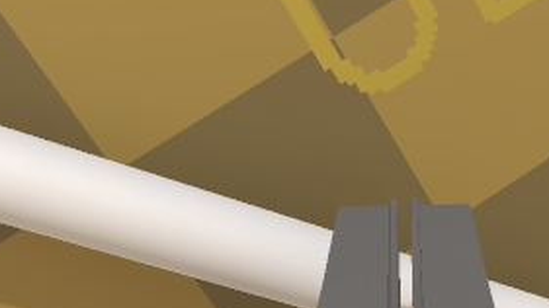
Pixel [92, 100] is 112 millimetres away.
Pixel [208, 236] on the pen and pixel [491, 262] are 39 millimetres apart.
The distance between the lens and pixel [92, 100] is 112 millimetres.
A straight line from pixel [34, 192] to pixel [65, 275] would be 17 millimetres long.
